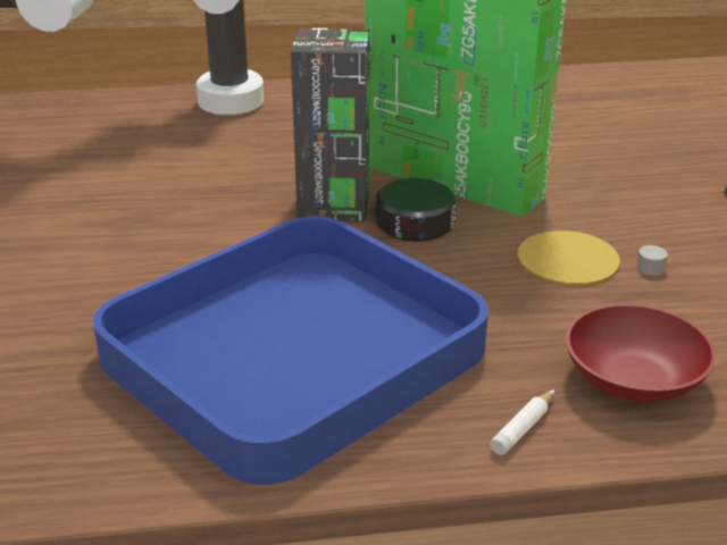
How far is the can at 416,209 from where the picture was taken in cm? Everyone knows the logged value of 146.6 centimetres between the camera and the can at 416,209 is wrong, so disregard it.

108.2 centimetres

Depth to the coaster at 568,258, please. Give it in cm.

106 centimetres

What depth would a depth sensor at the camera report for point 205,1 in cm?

129.5 centimetres

